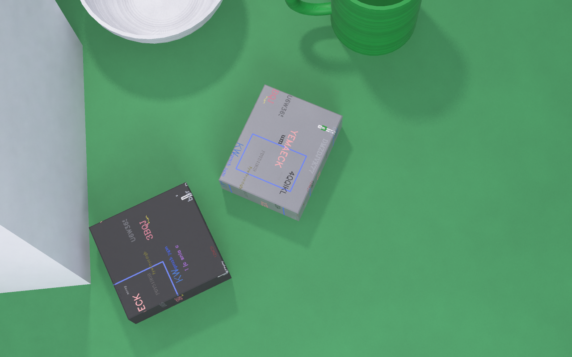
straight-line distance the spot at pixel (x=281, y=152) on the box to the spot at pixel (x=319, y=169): 1.3 inches.
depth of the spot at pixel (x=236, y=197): 27.4 inches.
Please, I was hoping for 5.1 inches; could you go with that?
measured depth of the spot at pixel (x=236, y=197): 27.4 inches.
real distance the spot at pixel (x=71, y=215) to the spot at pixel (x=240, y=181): 5 inches.
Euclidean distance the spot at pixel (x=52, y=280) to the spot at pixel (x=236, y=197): 6 inches.
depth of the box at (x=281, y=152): 26.6 inches.
